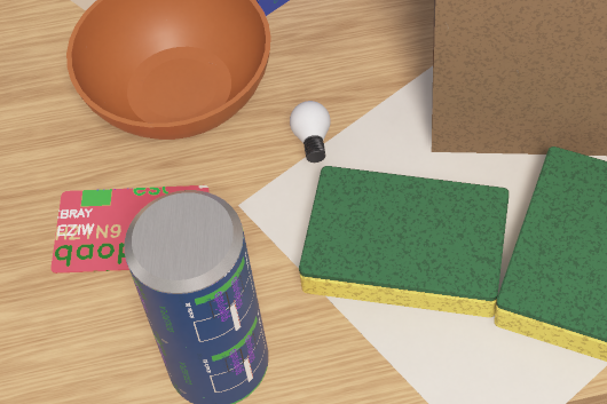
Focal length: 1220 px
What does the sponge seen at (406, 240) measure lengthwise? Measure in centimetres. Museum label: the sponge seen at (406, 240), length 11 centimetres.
It's 11 centimetres long.
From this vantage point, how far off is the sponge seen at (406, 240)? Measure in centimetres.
The depth is 68.7 centimetres.
